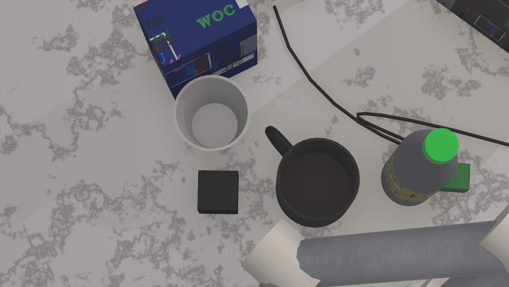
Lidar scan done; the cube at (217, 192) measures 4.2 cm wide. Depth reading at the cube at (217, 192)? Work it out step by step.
Actual size = 4.2 cm (as stated)
Edge pixels: (198, 191), (238, 192)
Size in the image = √((238 - 198)² + (192 - 191)²) = 40 px
Focal length ≈ 1130 px
Distance from the camera = focal length × actual size / size in the image = 1130 × 4.2 / 40 = 118.7 cm
